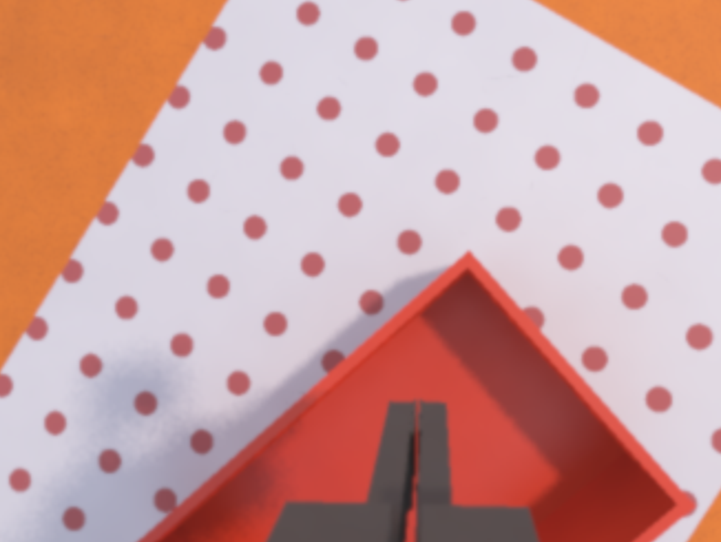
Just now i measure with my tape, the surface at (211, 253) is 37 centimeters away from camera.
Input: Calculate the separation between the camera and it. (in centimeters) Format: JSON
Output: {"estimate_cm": 37}
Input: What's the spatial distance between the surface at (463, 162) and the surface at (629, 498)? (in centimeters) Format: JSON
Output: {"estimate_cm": 22}
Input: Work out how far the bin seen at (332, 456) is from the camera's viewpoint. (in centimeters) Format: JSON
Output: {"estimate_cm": 34.4}
